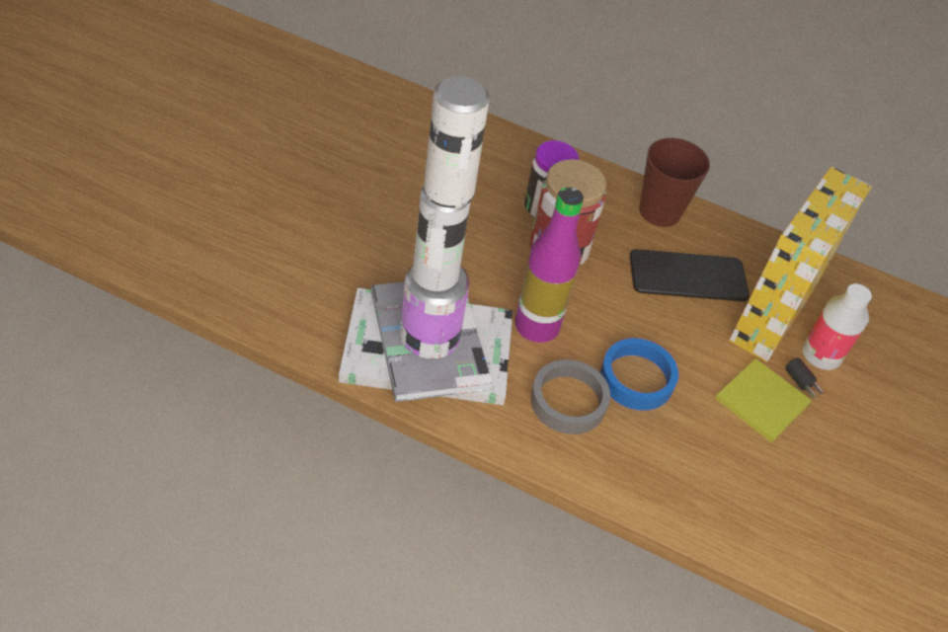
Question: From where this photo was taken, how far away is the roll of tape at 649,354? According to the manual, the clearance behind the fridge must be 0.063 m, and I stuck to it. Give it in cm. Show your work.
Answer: Actual size ~ 9.3 cm
Opposite edges: (603, 360), (674, 388)
Size in pixels = sqrt((674 - 603)**2 + (388 - 360)**2) = 76 px
Focal length ~ 1030 px
Depth = focal length * actual size / size in pixels = 1030 * 9.3 / 76 = 126.0 cm
